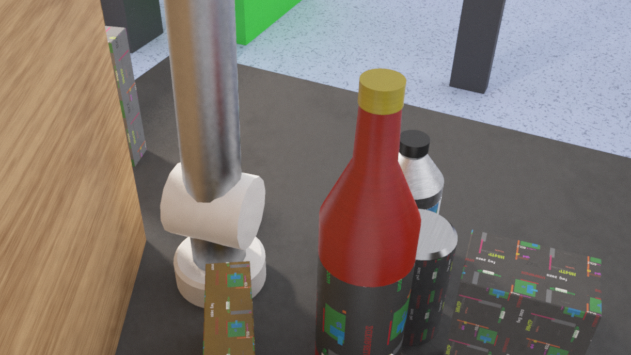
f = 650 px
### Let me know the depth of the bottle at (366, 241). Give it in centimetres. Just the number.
45.2

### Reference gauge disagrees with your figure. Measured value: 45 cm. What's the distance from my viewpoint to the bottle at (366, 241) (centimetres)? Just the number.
45

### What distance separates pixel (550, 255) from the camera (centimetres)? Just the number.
49.4

